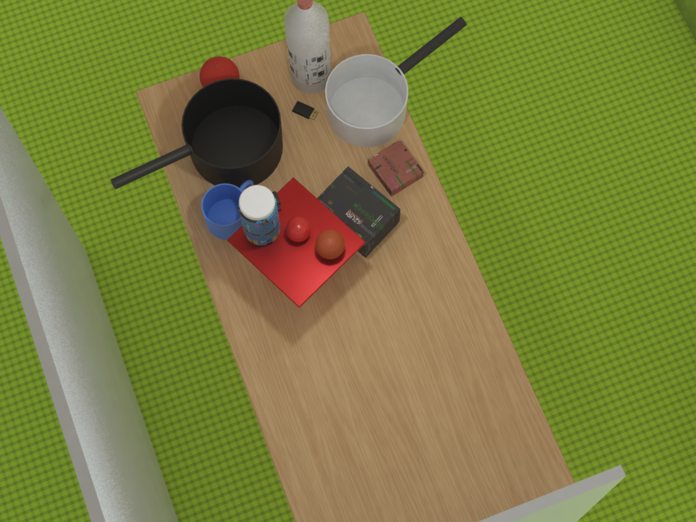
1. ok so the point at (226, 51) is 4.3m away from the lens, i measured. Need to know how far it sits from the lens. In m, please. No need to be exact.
4.3m.
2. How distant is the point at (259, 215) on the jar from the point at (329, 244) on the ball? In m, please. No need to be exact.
0.2m.
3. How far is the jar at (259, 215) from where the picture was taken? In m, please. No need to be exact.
2.8m.
